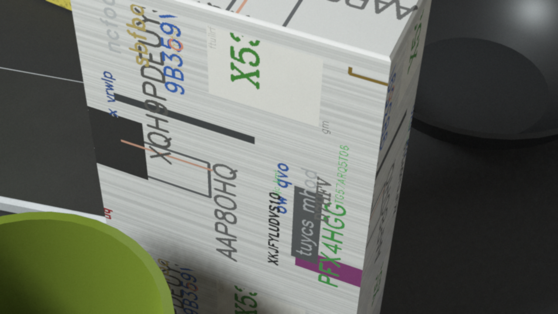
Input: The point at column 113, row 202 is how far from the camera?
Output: Around 0.332 m.
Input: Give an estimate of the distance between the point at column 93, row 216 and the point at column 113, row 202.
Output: Around 0.084 m.
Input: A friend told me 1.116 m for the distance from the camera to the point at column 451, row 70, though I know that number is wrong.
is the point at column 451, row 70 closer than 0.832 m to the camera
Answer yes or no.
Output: Yes.
